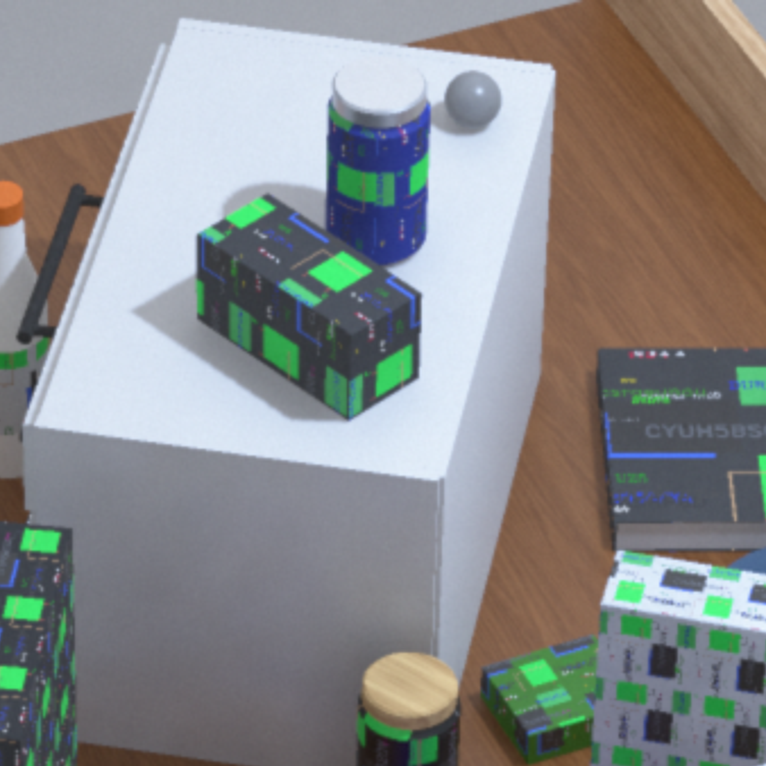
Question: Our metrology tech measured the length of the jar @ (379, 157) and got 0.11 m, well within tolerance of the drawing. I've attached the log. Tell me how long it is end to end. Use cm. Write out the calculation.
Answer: True span = 11.0 cm (given)
There's nothing to calculate: the length is 11.0 cm.
